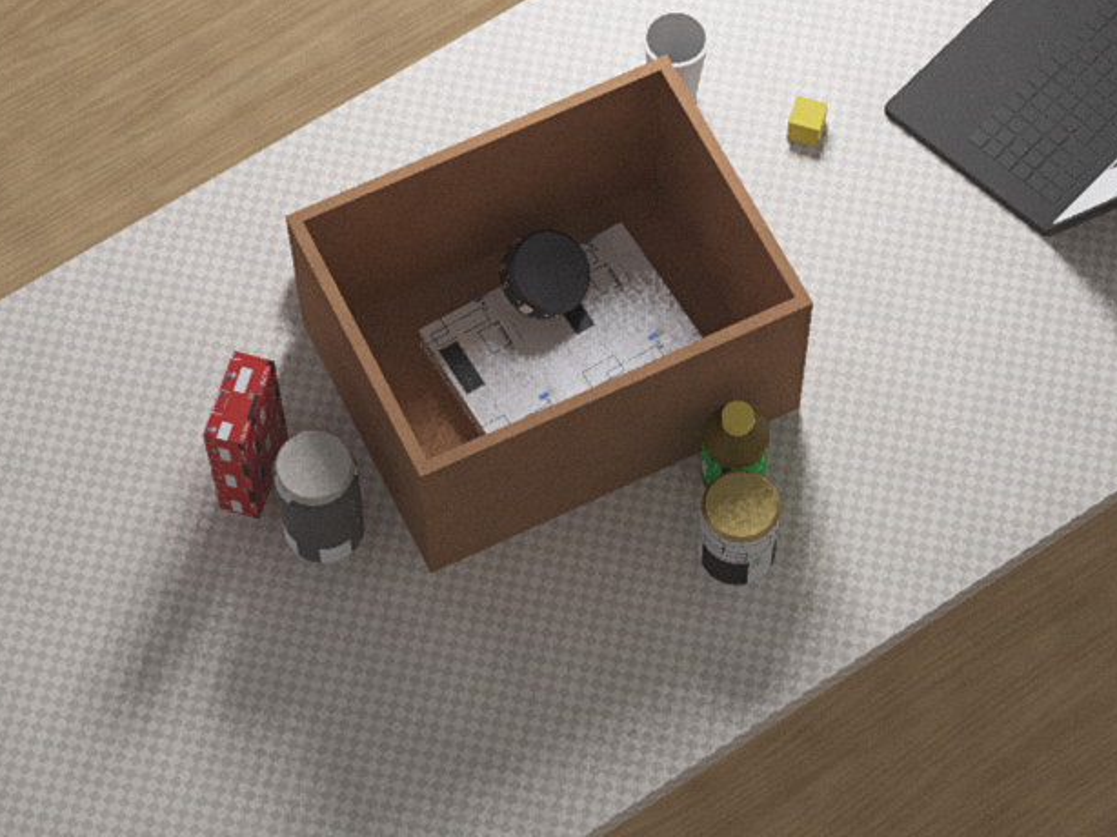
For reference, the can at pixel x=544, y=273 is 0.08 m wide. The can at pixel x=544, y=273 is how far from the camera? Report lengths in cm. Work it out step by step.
Real size: about 8.0 cm (given)
Edge pixels: (505, 294), (584, 254)
Size in the image = sqrt((584 - 505)^2 + (294 - 254)^2) = 89 px
Focal length: about 3320 px
Distance = focal length * real size / size in the image = 3320 * 8.0 / 89 = 298.4 cm
